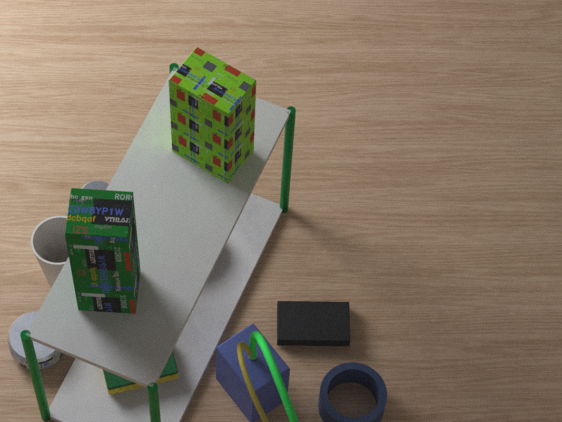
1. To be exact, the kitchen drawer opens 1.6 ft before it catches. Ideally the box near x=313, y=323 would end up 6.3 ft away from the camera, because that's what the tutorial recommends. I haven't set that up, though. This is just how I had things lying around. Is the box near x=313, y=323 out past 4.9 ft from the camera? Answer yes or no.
Yes
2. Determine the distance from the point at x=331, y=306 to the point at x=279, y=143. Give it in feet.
1 ft
